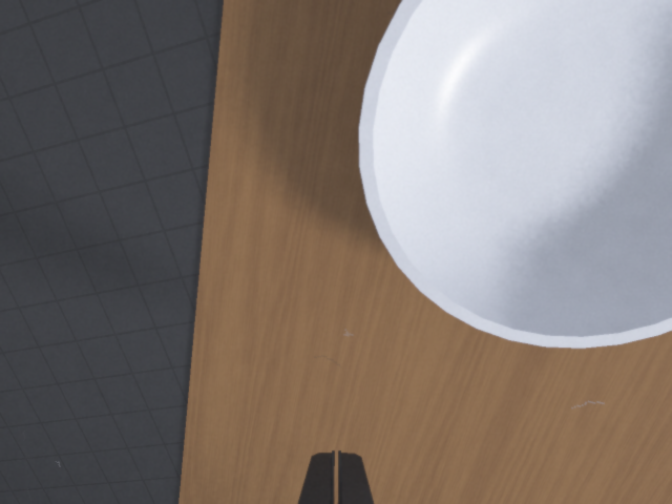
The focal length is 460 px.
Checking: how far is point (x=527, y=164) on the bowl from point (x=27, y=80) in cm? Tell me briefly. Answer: About 13.8 cm apart.
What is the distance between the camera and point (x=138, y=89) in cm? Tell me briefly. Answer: It's roughly 12.8 cm from the lens.
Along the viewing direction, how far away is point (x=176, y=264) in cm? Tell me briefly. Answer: Its depth is about 14.5 cm.
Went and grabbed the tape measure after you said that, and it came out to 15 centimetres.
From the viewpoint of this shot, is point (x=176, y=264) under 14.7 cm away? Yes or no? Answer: No
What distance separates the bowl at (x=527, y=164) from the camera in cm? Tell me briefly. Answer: 11.8 cm from the camera.
